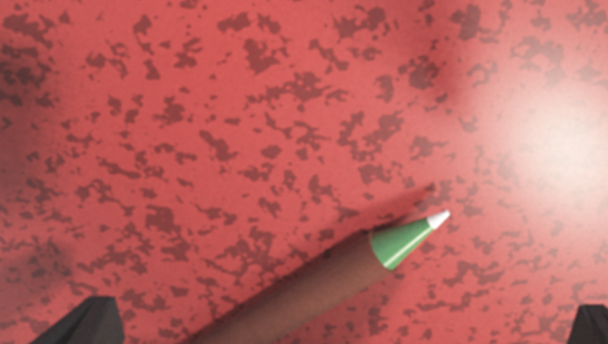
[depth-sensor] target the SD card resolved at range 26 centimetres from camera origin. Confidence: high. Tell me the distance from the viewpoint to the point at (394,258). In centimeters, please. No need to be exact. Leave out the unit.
13
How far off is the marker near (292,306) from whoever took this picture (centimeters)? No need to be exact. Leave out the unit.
14
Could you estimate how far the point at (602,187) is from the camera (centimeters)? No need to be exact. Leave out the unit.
12
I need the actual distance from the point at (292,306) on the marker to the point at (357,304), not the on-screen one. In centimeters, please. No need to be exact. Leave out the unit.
2
